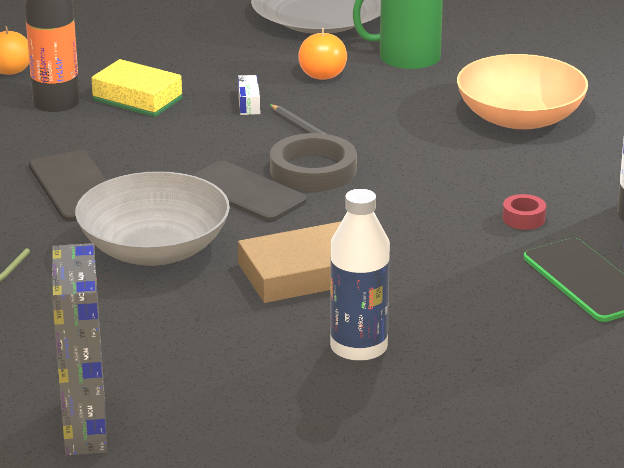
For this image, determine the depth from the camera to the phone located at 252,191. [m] 2.24 m
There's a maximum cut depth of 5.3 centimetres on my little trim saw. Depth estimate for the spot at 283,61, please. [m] 2.57 m
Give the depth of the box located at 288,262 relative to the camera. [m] 2.06 m
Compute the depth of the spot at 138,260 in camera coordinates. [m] 2.07 m
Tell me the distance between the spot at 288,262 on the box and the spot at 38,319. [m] 0.27 m
